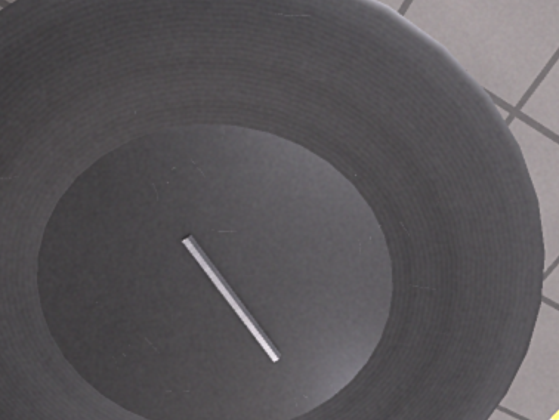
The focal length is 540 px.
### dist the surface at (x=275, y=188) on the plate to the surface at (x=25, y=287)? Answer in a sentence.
As the crow flies, the surface at (x=275, y=188) on the plate to the surface at (x=25, y=287) is 111 millimeters.

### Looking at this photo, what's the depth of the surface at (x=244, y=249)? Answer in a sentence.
In camera coordinates, the surface at (x=244, y=249) has a depth of 219 millimeters.

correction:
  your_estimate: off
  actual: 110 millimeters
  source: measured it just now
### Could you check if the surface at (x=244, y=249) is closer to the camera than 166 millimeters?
Yes

